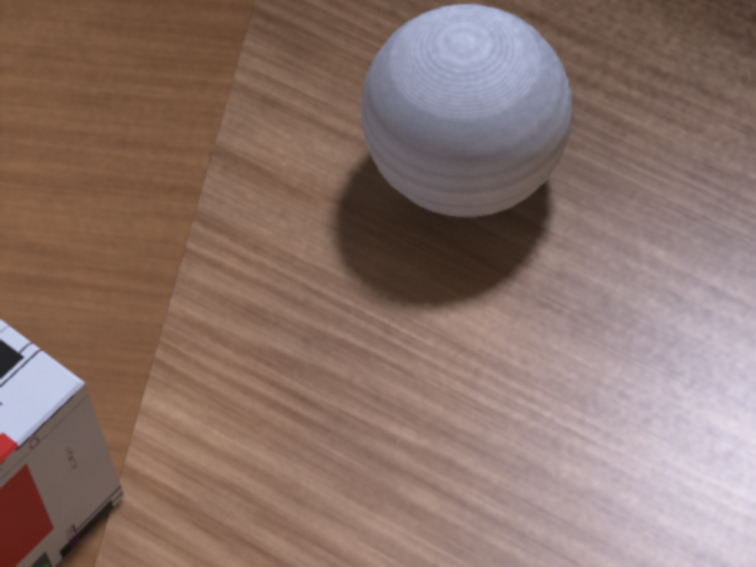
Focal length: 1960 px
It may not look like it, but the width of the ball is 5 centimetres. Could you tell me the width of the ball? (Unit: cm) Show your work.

True span = 5.0 cm (from the question)
There's nothing to calculate: the width is 5.0 cm.
